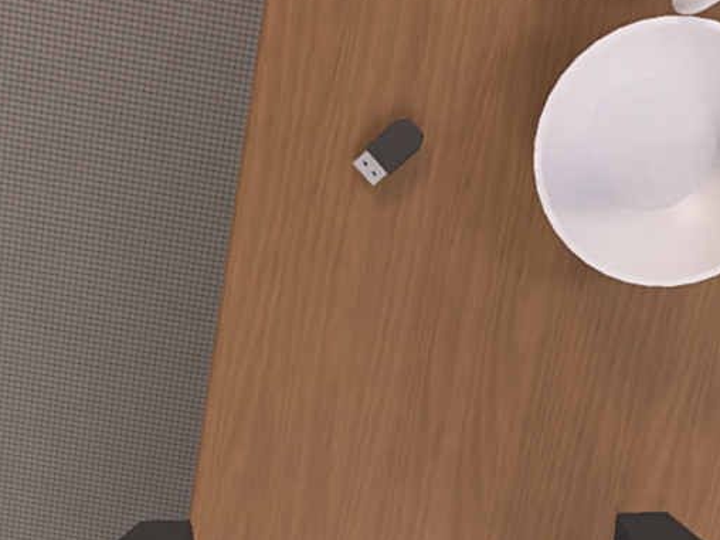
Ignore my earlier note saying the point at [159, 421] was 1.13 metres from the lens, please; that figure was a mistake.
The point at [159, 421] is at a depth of 1.464 metres.
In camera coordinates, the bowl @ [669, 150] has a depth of 0.458 metres.
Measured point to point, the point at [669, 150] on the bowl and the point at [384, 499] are 0.222 metres apart.
